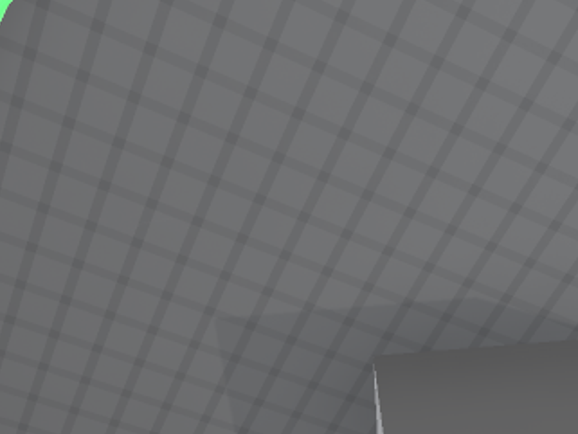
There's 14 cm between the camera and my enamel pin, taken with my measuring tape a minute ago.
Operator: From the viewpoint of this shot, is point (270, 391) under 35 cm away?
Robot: yes
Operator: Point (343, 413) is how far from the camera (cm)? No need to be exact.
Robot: 28
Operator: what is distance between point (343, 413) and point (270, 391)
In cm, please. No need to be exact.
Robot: 3
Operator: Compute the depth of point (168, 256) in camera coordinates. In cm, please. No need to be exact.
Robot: 25
